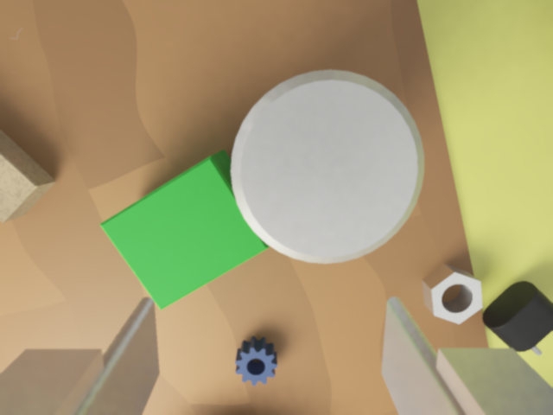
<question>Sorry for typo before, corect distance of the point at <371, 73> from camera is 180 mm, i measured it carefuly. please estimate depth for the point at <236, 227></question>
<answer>149 mm</answer>
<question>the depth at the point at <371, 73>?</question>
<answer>180 mm</answer>
